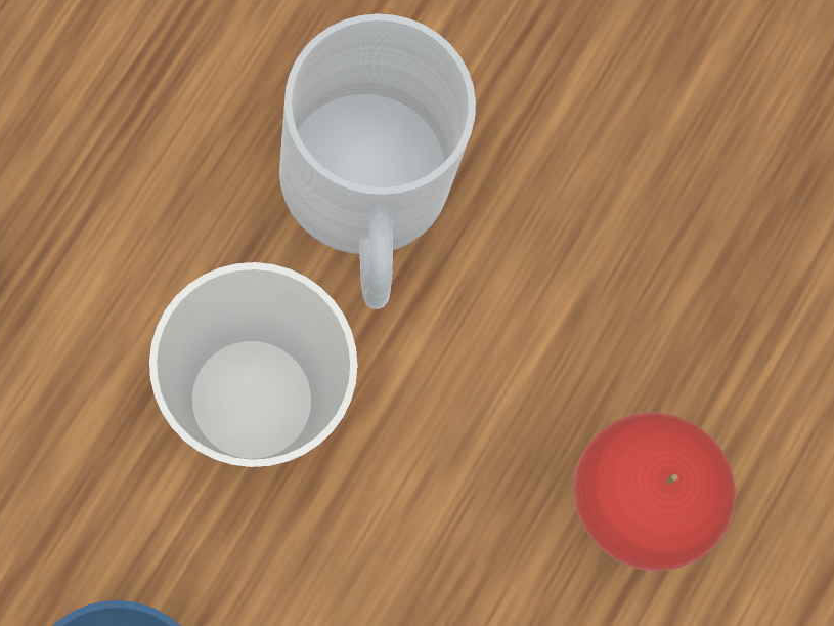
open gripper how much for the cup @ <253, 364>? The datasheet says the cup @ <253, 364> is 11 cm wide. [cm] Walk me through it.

Real span = 11.0 cm (your figure)
No estimate is needed, so the answer is 11.0 cm.
